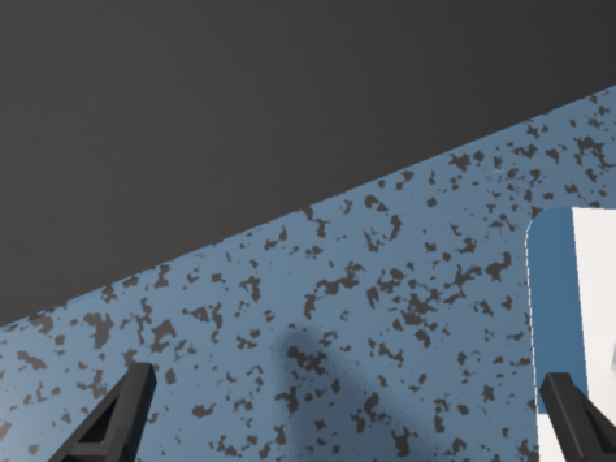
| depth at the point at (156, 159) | 103.9 cm |
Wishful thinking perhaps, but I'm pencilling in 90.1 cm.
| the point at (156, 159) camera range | 103.9 cm |
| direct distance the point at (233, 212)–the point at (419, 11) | 57.7 cm |
